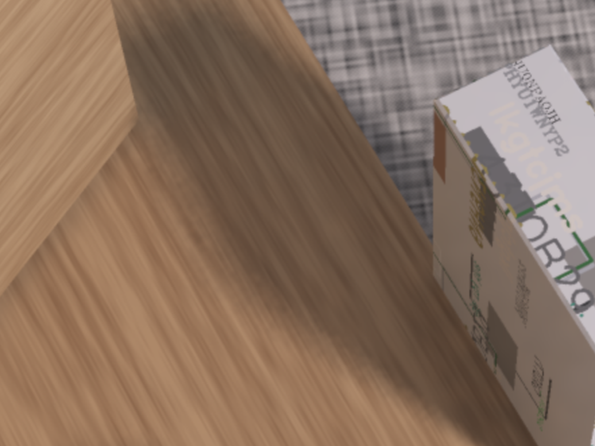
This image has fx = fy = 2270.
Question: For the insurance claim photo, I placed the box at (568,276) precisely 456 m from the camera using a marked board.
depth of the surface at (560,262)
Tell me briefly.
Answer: I'd say 458 mm.

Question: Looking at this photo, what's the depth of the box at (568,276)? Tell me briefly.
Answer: 456 m can't be right. It looks like about 456 mm.

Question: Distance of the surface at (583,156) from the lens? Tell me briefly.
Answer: I'd estimate 468 mm.

